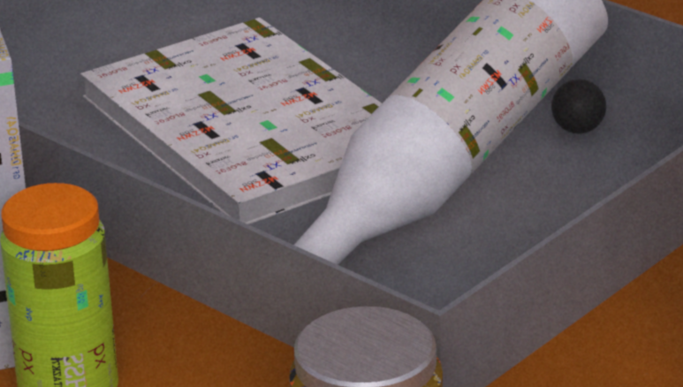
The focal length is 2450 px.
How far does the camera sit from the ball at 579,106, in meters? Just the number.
1.75
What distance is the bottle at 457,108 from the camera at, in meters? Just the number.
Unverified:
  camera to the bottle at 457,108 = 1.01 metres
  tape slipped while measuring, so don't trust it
1.61
